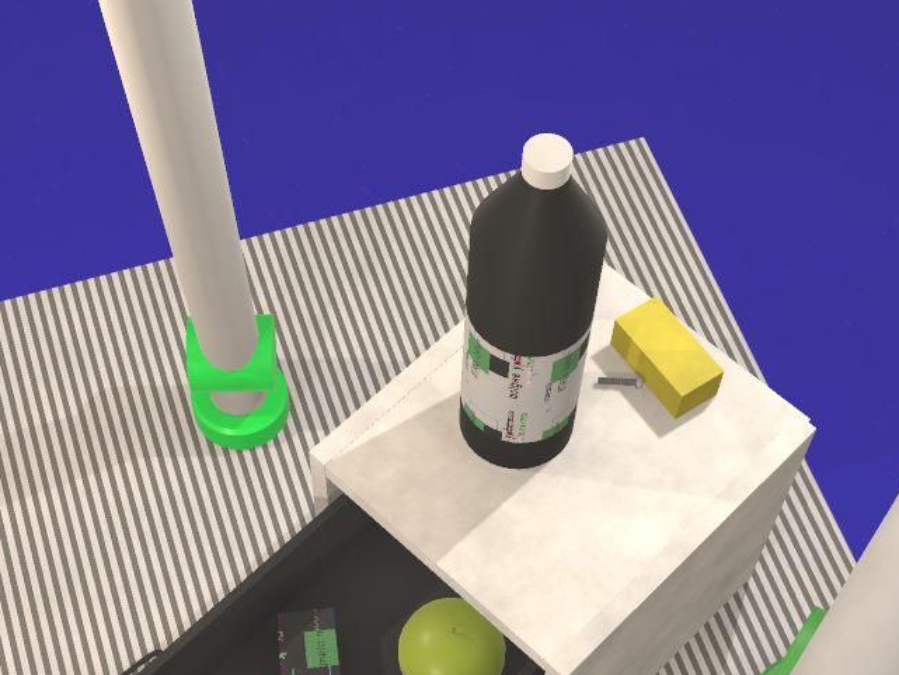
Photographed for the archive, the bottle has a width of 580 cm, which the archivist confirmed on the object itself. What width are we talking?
That 580 cm doesn't fit this picture. I'd estimate 8.4 cm.
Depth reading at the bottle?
About 103.3 cm
